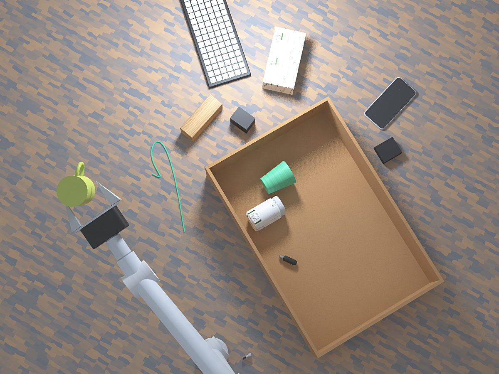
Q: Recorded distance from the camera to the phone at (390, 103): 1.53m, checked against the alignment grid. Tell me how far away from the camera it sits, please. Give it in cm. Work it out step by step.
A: Distance from the camera ~ 153.0 cm, as given
Answer: 153.0 cm
